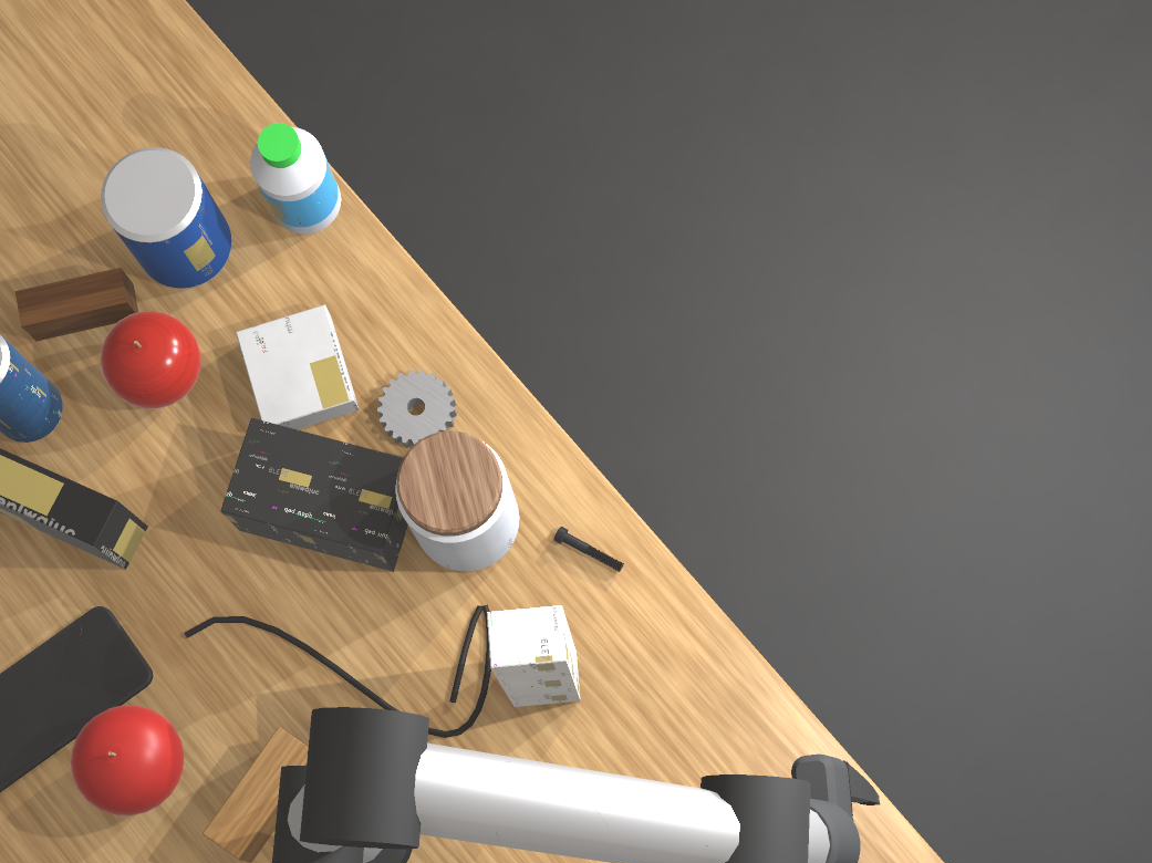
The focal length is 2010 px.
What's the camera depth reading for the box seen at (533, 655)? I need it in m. 1.3 m
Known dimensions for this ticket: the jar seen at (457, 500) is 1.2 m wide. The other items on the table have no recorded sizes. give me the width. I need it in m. 1.2 m can't be right. It looks like about 0.08 m.
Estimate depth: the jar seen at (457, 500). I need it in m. 1.39 m
